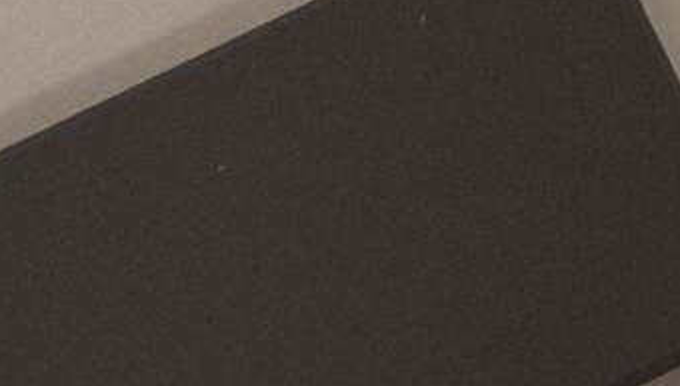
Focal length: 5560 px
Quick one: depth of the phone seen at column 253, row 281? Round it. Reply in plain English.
32 in, roughly.
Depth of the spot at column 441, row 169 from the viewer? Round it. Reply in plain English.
It's about 32 in away.
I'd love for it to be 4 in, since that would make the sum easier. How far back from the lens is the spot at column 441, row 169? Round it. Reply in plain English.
I'd say 32 in.
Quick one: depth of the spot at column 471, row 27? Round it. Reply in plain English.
It's about 32 in away.
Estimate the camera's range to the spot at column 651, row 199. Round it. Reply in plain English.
The depth is 32 in.
